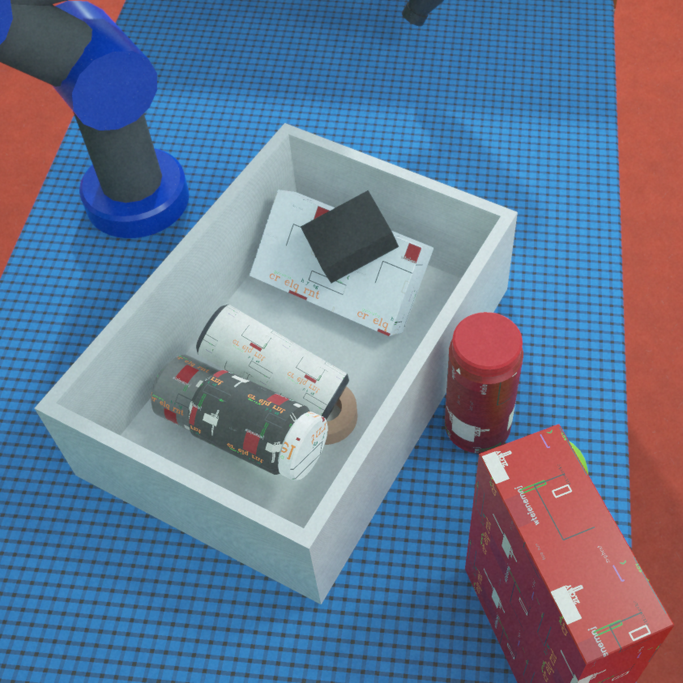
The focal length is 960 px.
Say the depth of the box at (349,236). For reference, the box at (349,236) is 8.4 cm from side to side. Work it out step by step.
Physical size: about 8.4 cm (given)
Opposite edges: (315, 255), (383, 218)
Apparent size = sqrt((383 - 315)^2 + (255 - 218)^2) = 77 px
Distance from the camera = focal length * physical size / apparent size = 960 * 8.4 / 77 = 104.7 cm
